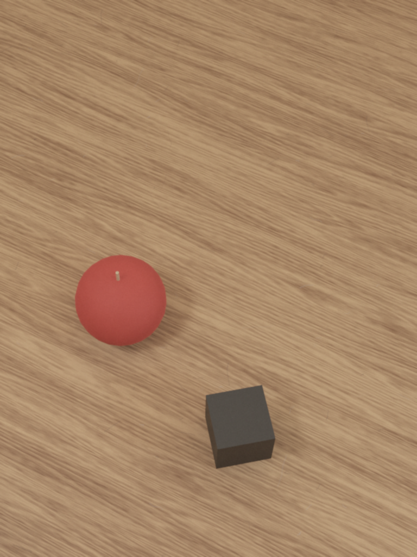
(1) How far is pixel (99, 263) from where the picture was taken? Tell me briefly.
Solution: 29.6 in from the camera.
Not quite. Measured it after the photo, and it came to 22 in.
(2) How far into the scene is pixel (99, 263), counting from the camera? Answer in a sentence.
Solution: It's 22 in, as stated.
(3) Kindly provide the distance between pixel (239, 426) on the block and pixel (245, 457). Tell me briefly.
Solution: Straight line: 1 in.
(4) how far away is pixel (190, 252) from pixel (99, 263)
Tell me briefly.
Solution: 3 in
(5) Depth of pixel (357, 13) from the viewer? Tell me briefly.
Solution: 28.5 in.
